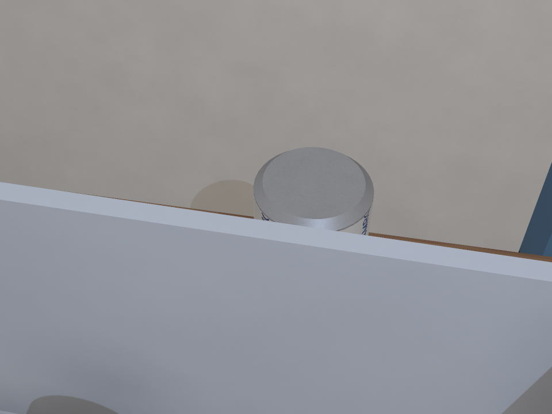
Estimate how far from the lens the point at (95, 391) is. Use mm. 359 millimetres.
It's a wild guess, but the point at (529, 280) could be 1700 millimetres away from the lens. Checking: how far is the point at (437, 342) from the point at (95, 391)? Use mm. 171 millimetres.
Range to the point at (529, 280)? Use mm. 246 millimetres.
